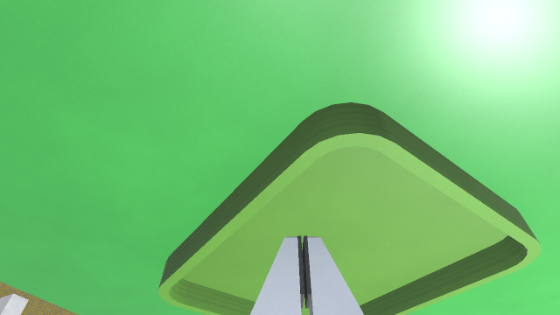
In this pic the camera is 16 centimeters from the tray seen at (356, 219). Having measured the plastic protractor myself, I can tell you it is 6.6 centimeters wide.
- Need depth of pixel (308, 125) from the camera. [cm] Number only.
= 11.8
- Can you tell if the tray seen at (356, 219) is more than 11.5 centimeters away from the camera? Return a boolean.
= true
